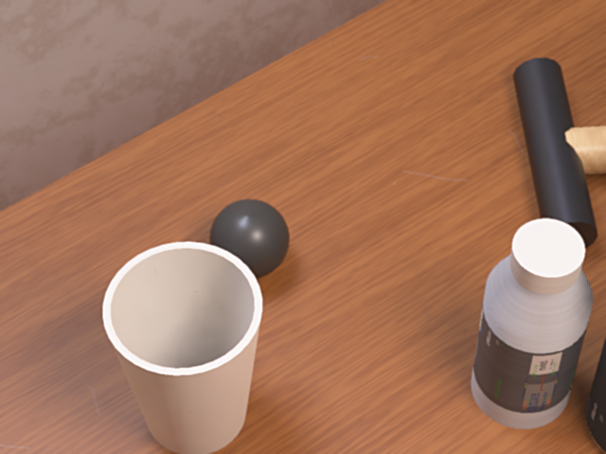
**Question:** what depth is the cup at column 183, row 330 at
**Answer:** About 0.72 m.

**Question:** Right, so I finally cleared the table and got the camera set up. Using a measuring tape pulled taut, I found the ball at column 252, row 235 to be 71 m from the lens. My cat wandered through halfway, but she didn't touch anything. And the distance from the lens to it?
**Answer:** That 71 m doesn't fit this picture. I'd estimate 0.748 m.

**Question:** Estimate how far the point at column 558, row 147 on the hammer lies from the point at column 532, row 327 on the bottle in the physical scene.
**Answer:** I get 0.16 m.

